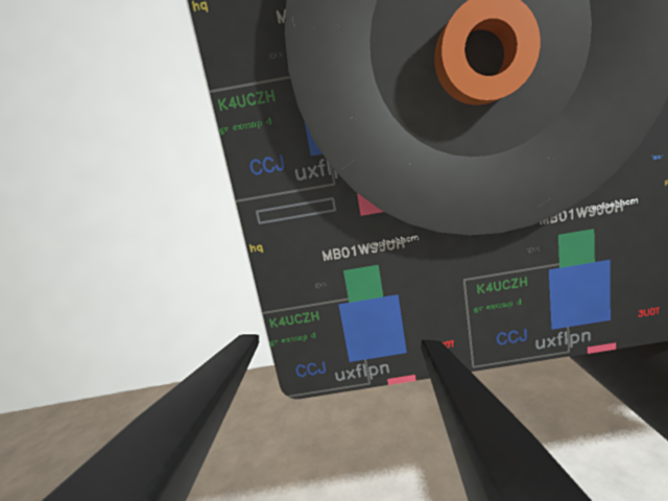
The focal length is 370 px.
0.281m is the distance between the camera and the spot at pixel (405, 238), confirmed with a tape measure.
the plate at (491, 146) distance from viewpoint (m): 0.26
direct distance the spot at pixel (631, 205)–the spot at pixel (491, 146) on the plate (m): 0.12
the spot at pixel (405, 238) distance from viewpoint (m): 0.281
